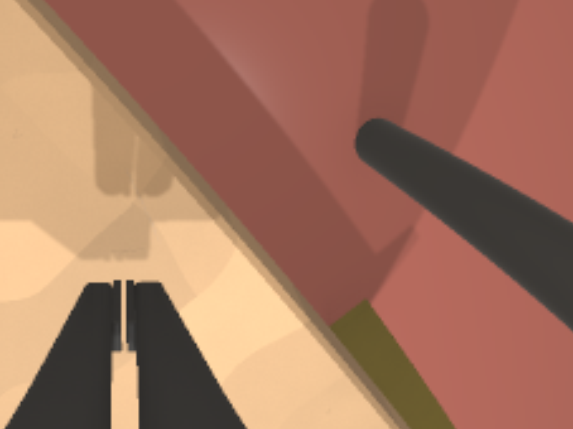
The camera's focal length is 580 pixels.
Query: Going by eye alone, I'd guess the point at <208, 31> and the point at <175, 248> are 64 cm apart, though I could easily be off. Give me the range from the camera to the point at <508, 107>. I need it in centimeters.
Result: 113.5
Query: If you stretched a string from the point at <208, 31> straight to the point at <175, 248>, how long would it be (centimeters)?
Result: 85.8
